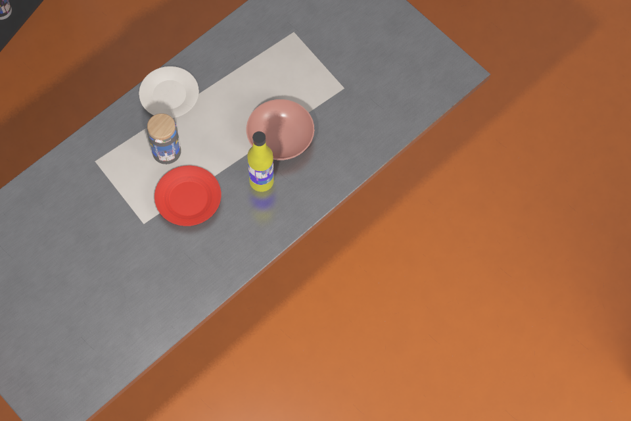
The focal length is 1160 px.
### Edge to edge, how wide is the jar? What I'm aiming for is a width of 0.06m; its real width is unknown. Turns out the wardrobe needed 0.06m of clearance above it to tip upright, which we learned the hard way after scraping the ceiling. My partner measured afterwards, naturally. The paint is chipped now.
0.07m

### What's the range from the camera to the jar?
2.75m

